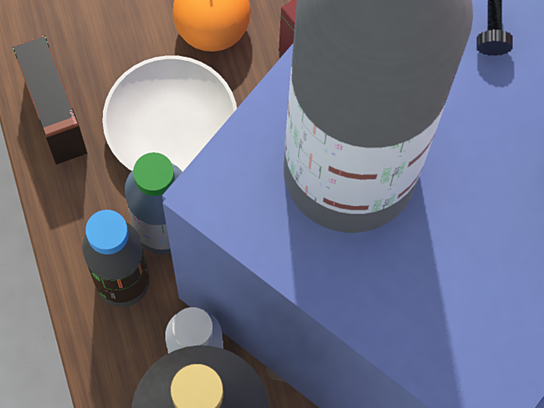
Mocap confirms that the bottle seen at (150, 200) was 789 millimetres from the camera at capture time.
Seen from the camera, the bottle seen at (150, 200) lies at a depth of 789 millimetres.
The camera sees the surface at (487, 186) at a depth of 690 millimetres.
